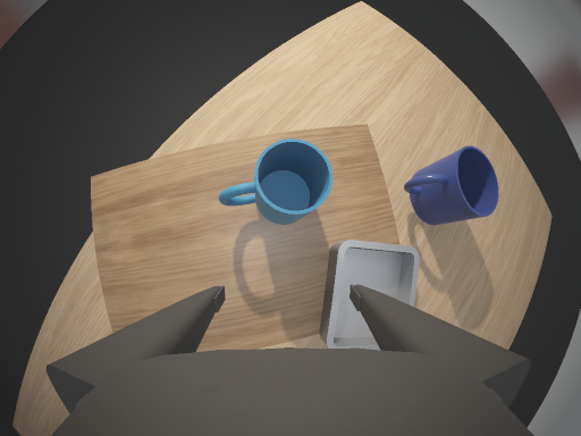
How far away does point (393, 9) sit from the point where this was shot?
159.1 cm
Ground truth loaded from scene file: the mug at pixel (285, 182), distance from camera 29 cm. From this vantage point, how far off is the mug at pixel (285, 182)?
29 cm
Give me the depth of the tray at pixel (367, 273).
29.1 cm
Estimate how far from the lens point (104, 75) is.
115 cm
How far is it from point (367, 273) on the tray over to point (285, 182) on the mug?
15.1 cm
